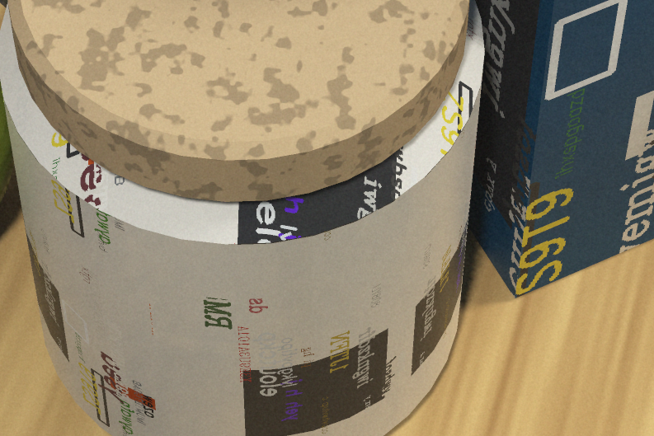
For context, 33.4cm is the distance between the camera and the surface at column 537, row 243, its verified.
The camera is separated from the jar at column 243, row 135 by 26.7cm.
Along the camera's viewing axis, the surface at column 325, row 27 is 27.6cm out.
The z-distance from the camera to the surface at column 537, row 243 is 33.4cm.
